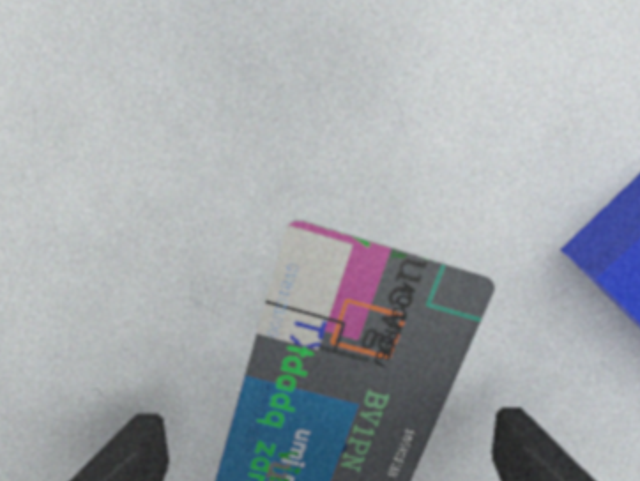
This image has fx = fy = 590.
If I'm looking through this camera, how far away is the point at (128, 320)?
About 14.9 cm from the camera.
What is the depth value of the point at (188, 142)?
13.6 cm or so.
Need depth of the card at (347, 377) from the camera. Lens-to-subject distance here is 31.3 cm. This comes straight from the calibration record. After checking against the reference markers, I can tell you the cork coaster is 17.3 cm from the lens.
31.3 cm from the camera.
